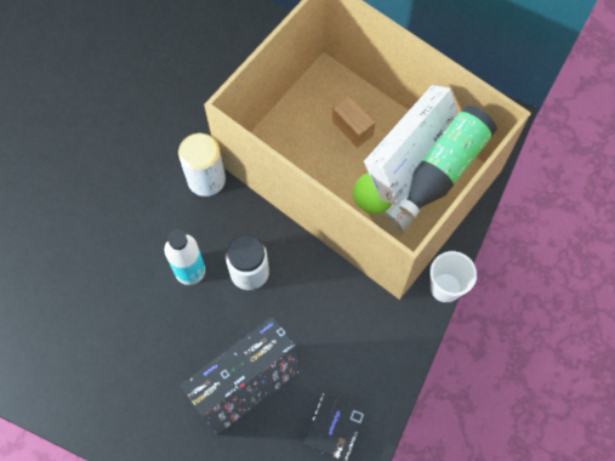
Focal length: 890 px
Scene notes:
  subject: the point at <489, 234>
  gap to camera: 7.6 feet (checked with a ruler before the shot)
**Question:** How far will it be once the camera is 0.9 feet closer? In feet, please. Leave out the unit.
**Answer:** 6.7

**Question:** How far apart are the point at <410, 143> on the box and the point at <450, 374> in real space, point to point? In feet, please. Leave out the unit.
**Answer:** 3.2

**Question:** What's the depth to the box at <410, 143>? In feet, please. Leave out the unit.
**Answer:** 4.5

